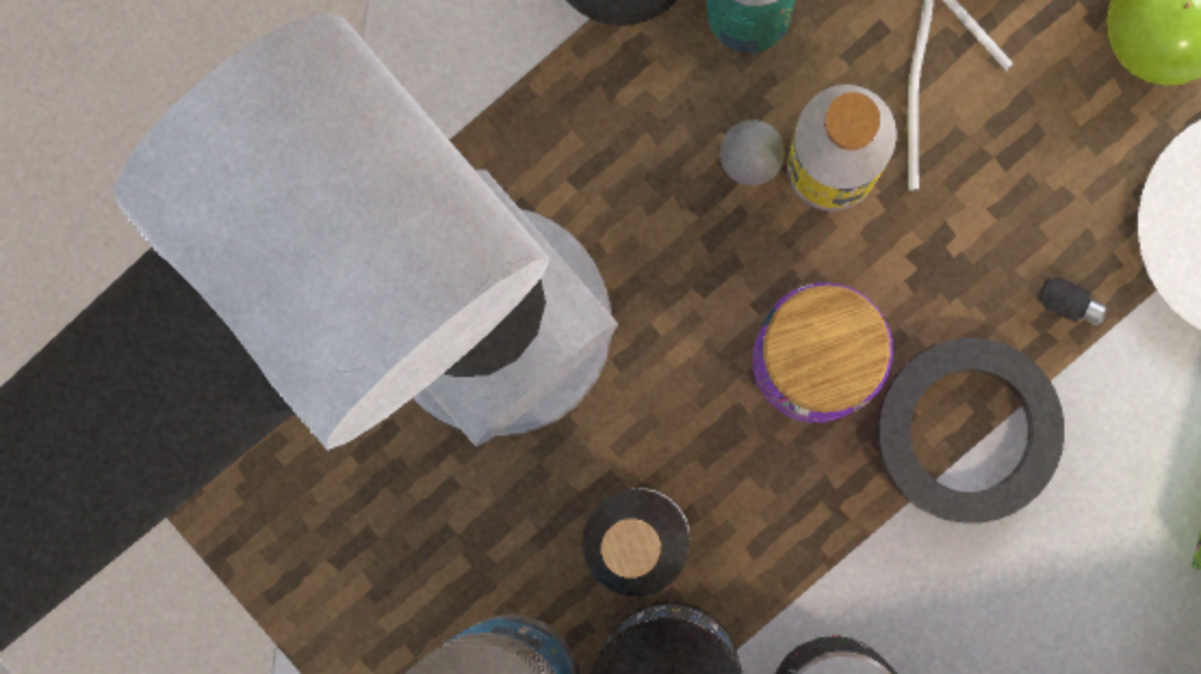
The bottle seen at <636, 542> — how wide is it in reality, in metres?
0.057 m.

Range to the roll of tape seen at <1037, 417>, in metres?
1.245 m.

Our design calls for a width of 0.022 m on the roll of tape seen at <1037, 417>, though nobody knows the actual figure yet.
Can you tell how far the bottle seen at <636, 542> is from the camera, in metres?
1.039 m.

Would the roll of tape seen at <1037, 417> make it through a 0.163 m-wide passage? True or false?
True.

